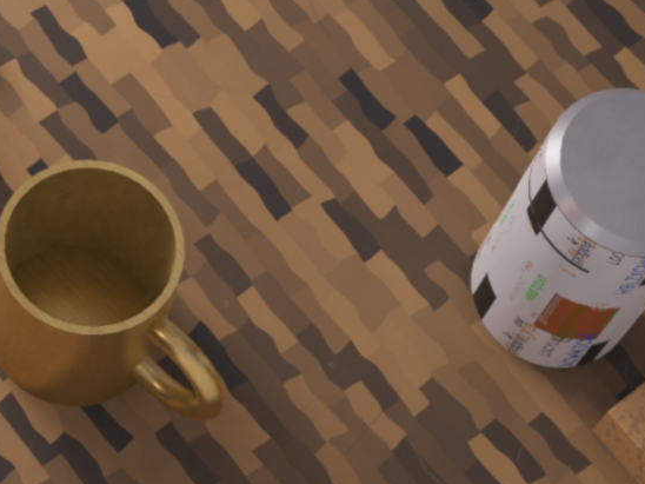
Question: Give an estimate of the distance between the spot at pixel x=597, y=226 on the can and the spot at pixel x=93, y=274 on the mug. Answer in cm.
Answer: Roughly 20.5 centimetres.

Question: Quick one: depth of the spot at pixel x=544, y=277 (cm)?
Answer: Roughly 86.9 centimetres.

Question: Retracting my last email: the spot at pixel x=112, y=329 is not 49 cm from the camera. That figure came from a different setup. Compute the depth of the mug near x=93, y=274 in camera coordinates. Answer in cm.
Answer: Roughly 91.2 centimetres.

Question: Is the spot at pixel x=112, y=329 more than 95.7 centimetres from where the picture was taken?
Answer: No.

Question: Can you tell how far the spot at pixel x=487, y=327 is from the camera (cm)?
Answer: Roughly 93.1 centimetres.

